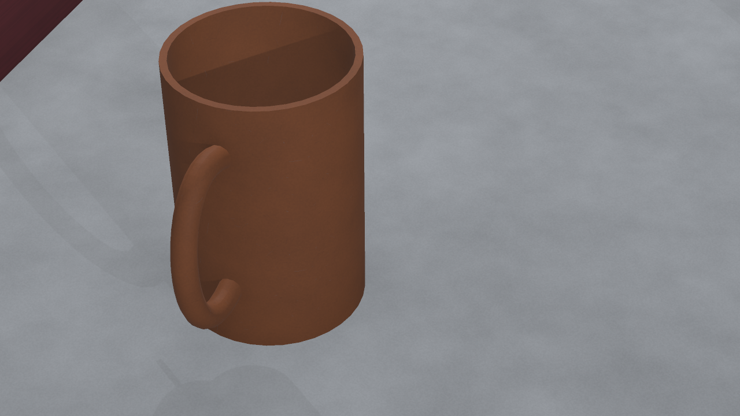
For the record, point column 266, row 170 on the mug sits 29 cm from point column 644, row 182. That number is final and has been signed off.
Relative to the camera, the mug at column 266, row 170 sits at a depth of 71.2 cm.
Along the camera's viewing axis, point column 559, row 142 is 93.2 cm out.
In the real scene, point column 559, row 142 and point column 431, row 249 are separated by 13.8 cm, point to point.
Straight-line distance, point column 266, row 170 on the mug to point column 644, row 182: 29 cm.
